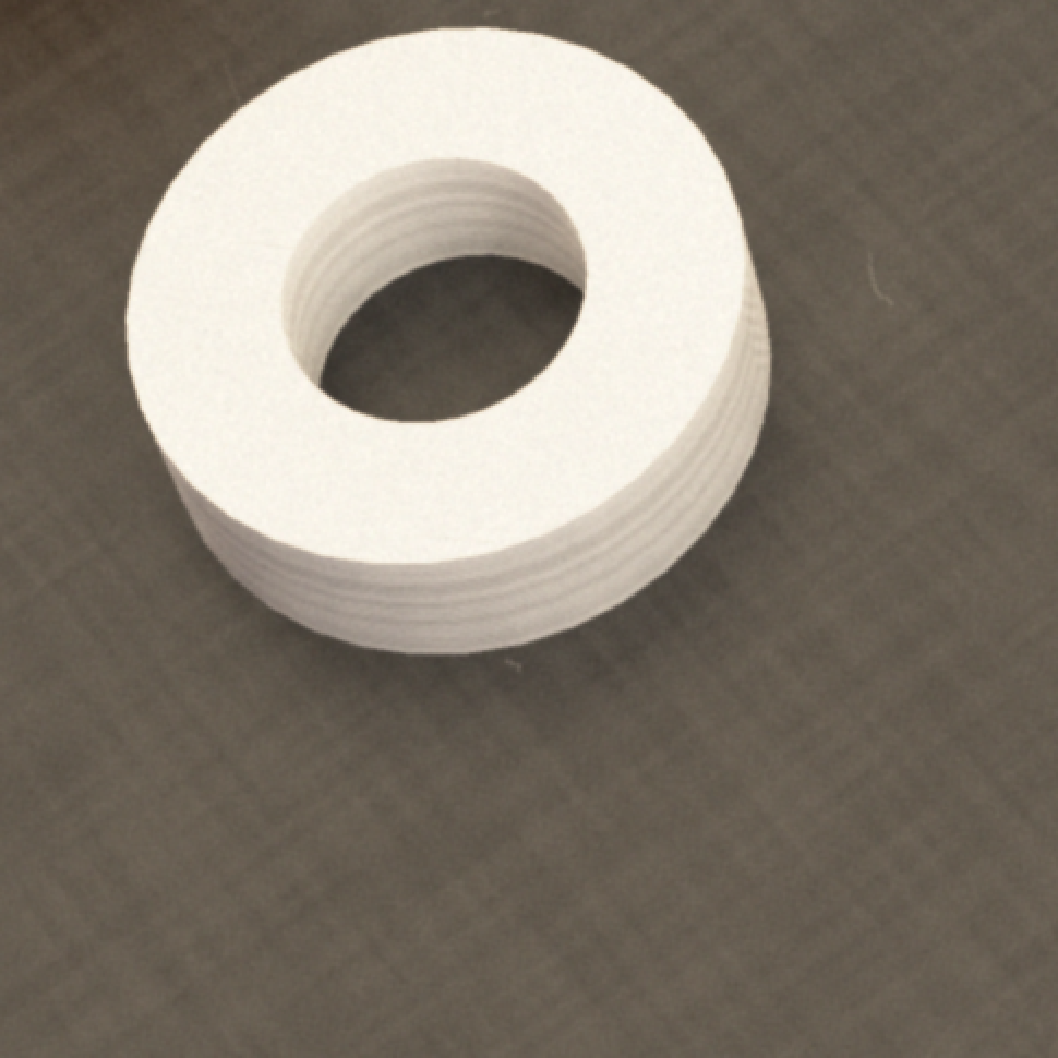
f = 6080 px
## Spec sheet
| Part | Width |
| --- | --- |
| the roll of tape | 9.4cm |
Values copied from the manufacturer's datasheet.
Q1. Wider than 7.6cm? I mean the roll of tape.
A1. yes

